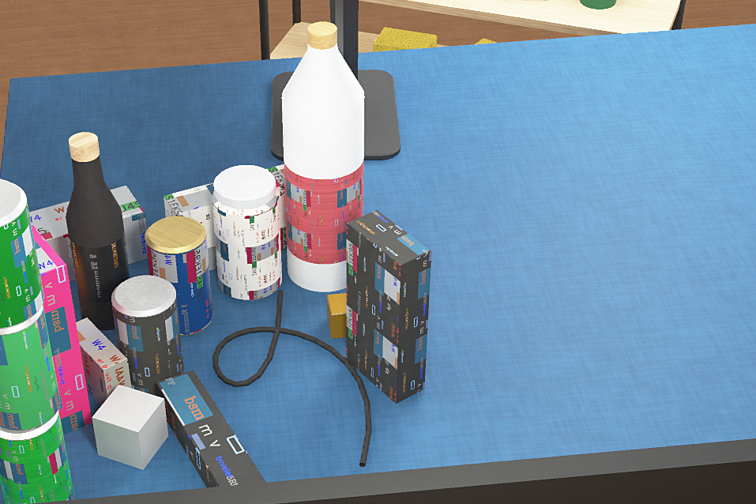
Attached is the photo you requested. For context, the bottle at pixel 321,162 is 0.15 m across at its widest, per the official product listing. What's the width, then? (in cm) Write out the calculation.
True span ≈ 15.0 cm (given)
There's nothing to calculate: the width is 15.0 cm.
